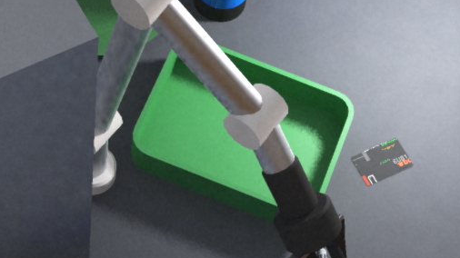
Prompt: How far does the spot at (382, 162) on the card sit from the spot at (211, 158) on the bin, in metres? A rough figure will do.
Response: 0.3

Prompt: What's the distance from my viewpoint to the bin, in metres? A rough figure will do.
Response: 1.8

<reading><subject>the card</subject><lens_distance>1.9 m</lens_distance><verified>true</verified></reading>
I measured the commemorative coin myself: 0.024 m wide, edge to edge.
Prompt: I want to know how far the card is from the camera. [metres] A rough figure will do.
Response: 1.9

